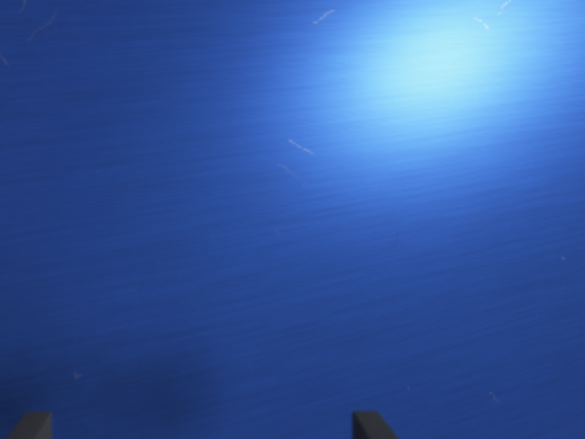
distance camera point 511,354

244 millimeters

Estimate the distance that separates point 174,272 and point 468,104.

141 millimeters

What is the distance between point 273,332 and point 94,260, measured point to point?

64 millimeters

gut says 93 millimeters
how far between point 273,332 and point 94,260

64 millimeters

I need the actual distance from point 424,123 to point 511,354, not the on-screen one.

93 millimeters

